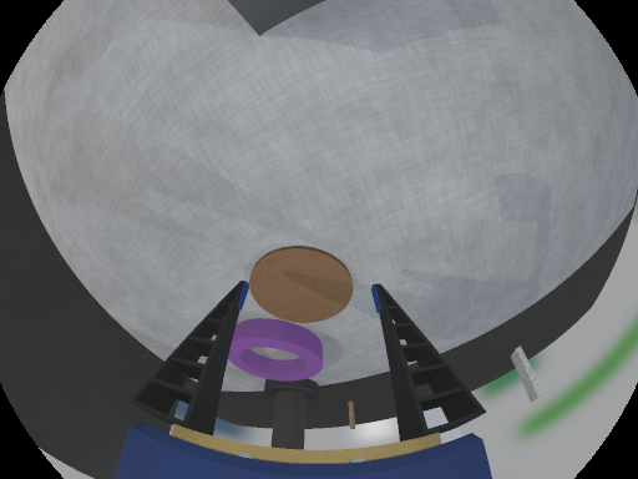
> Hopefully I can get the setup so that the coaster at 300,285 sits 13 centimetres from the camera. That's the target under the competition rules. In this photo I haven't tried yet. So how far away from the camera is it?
Around 17.4 centimetres.
